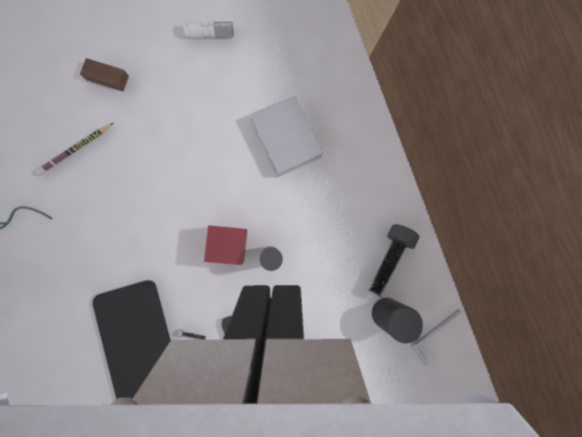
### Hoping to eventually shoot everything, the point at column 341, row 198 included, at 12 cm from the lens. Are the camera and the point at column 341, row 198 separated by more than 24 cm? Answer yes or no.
yes

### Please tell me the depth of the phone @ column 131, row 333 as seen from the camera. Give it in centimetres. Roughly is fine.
approx. 36 cm

